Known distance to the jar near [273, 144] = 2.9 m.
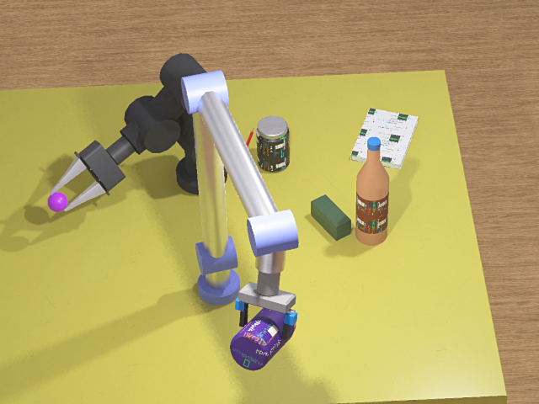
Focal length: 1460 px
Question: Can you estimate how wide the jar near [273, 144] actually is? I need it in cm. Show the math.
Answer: Distance from the camera = 290.0 cm (given)
Edge pixels: (257, 144), (289, 143)
Span in pixels = sqrt((289 - 257)**2 + (144 - 143)**2) = 32 px
True span = distance from the camera * span in pixels / focal length = 290.0 * 32 / 1460 = 6.4 cm
